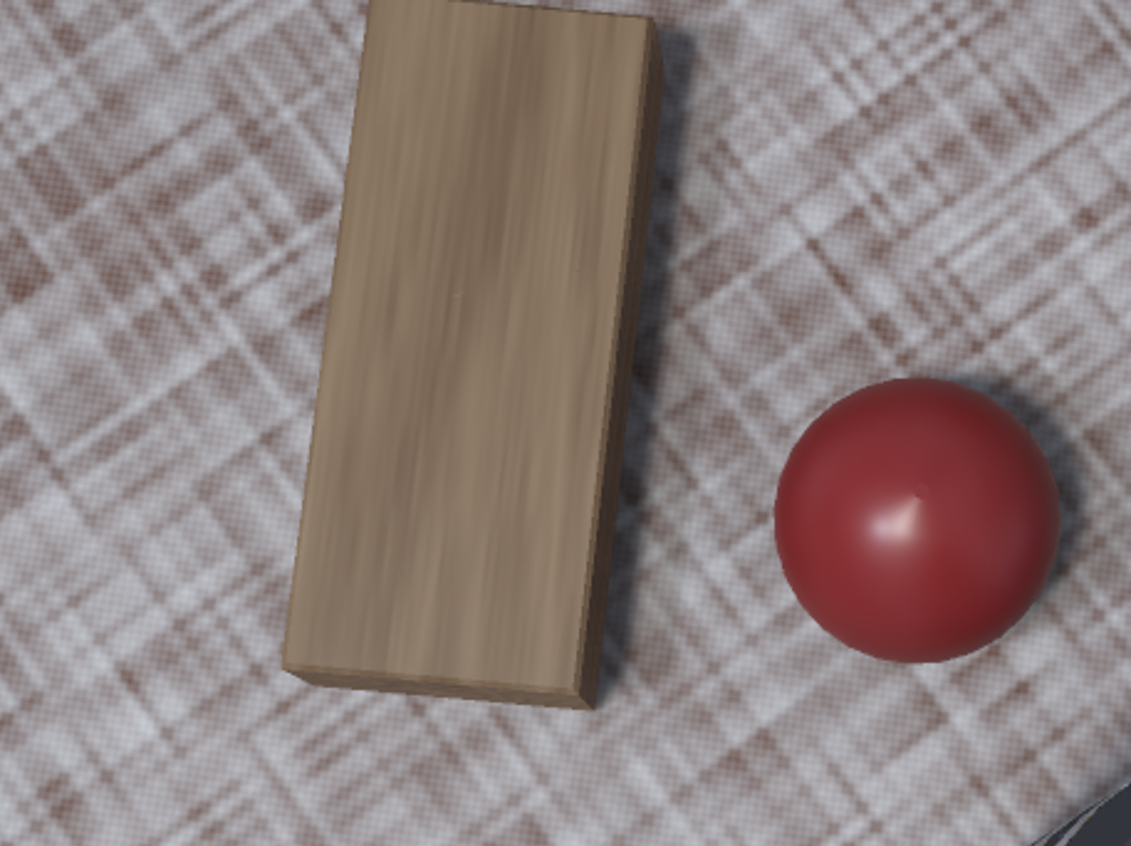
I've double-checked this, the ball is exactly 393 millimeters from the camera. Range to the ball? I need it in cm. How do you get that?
Distance = 39.3 cm (from the question)
There's nothing to calculate: the depth is 39.3 cm.
